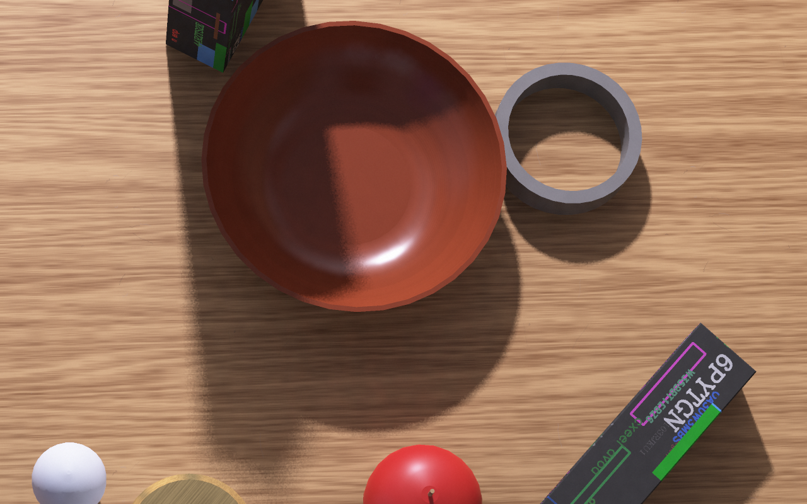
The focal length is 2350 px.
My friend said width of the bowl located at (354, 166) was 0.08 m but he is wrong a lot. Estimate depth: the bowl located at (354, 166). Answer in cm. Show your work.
Physical size ≈ 18.3 cm
Edge pixels: (215, 101), (492, 231)
Apparent size = √((492 - 215)² + (231 - 101)²) = 306 px
Distance = focal length × physical size / apparent size = 2350 × 18.3 / 306 = 140.5 cm
